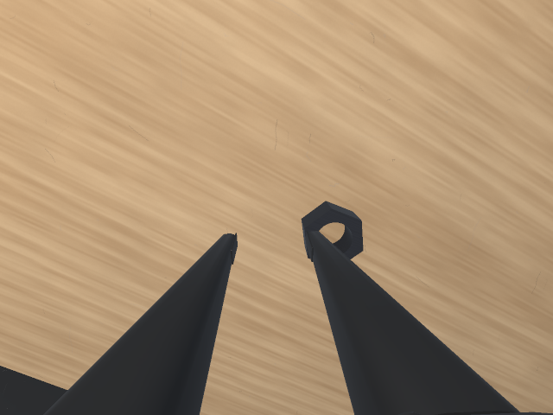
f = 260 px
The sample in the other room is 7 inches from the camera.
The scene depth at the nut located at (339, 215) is 6.9 inches.
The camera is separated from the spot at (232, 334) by 8.9 inches.
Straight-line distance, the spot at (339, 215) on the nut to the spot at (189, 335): 5.1 inches.
